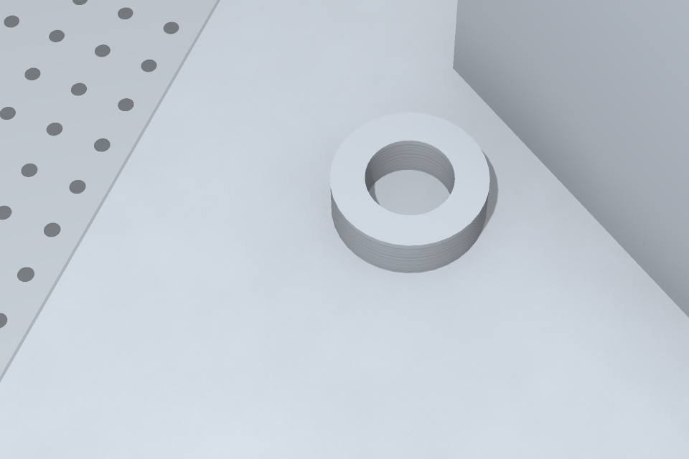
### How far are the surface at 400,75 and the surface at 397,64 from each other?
Approx. 0.5 cm

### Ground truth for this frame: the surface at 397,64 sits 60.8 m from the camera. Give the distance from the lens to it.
It looks closer to 60.8 cm, so I'd double-check that 60.8 m.

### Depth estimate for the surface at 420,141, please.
Approx. 56.5 cm

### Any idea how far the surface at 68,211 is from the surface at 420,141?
Approx. 96.9 cm

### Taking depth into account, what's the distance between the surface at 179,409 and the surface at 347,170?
Approx. 10.4 cm

